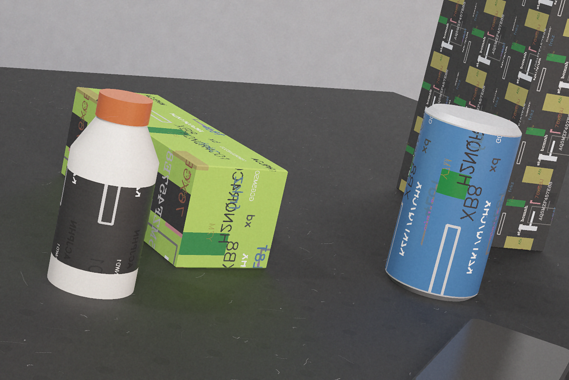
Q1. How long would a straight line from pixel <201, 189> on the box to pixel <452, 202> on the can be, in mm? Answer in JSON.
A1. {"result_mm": 167}

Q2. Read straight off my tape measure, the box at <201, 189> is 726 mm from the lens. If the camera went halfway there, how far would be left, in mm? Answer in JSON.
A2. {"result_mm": 363}

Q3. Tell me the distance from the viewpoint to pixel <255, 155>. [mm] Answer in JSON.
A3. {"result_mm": 779}

